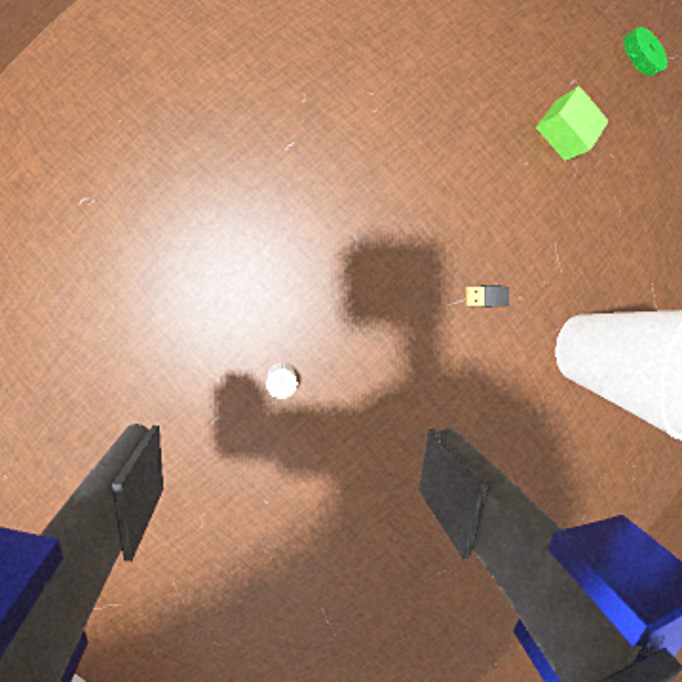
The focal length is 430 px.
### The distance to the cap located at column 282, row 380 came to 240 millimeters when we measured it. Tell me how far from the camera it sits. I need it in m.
0.24 metres, as you mentioned.

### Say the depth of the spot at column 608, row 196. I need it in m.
That's 0.283 metres.

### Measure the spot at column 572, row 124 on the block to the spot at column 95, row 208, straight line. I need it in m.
It comes to 0.323 metres.

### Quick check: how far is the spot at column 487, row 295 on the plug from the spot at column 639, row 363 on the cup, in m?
Straight line: 0.107 metres.

